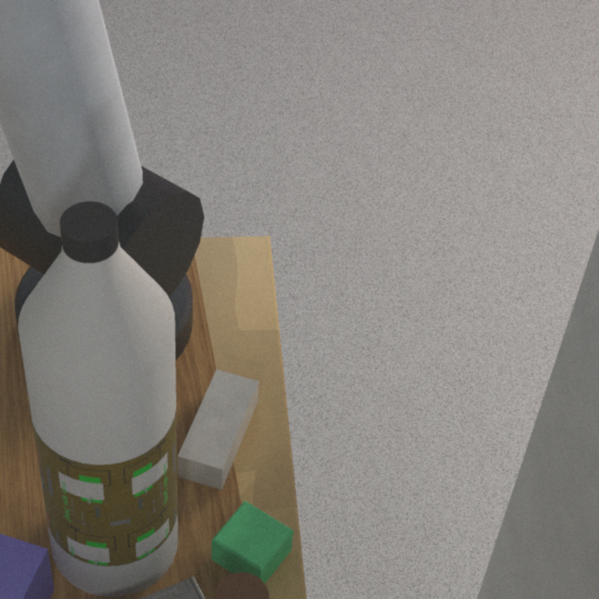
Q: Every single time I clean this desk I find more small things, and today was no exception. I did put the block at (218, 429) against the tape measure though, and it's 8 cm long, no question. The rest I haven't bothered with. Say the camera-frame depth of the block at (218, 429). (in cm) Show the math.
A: Real span = 8.0 cm (your figure)
Edge pixels: (196, 481), (239, 376)
Span in pixels = √((239 - 196)² + (481 - 376)²) = 113 px
Focal length ≈ 1300 px
Distance = focal length × real span / span in pixels = 1300 × 8.0 / 113 = 92.0 cm
